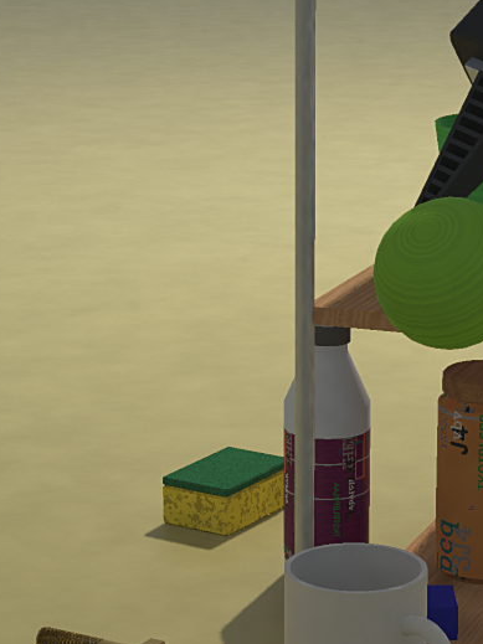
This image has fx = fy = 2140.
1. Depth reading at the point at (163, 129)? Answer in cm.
Roughly 328 centimeters.
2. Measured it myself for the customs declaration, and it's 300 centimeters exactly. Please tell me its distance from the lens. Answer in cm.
300 centimeters.
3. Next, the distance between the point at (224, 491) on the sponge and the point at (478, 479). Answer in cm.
Roughly 20 centimeters.
